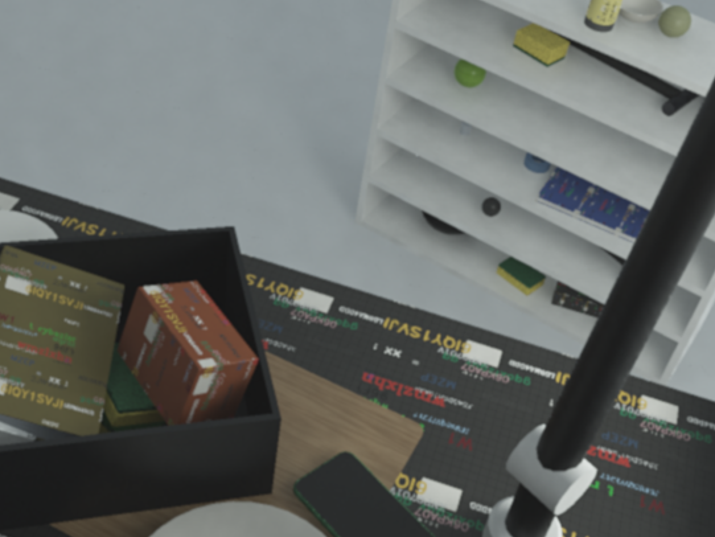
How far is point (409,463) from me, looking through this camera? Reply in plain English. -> I'd say 108.1 centimeters.
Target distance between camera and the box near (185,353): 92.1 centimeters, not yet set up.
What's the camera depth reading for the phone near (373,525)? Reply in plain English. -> Roughly 101.2 centimeters from the viewpoint.
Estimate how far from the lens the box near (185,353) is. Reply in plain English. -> 95 centimeters, roughly.
